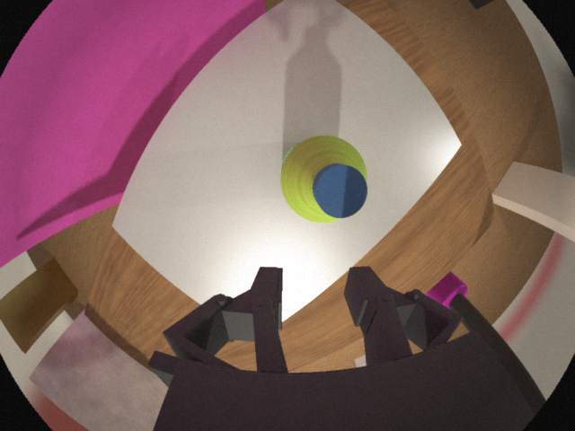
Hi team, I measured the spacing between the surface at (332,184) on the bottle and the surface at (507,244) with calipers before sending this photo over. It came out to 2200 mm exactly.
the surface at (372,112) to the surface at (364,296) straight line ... 186 mm
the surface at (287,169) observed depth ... 108 mm
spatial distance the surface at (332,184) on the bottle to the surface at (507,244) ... 2200 mm
